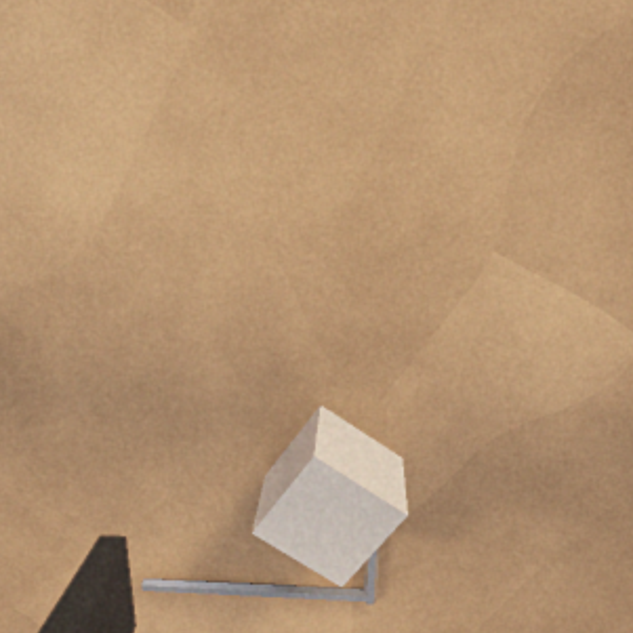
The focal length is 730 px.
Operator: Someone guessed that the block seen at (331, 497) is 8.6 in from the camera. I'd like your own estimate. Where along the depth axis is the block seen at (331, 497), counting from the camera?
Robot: About 8.2 in
